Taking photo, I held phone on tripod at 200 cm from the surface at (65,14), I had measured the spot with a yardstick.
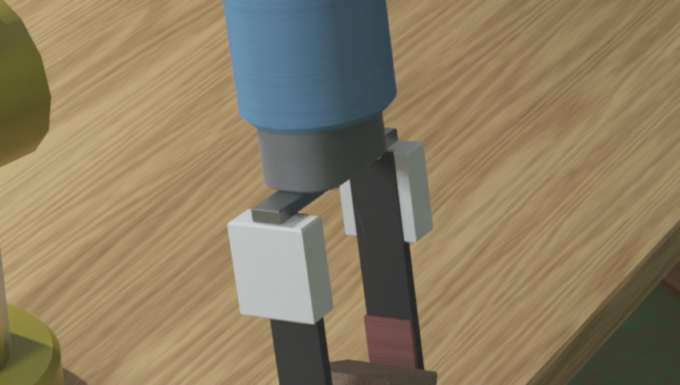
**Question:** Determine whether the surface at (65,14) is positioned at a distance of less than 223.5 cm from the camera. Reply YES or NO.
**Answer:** YES

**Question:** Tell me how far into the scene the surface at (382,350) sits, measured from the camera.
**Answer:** 121.8 cm

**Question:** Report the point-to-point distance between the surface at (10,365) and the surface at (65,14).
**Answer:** 59.2 cm

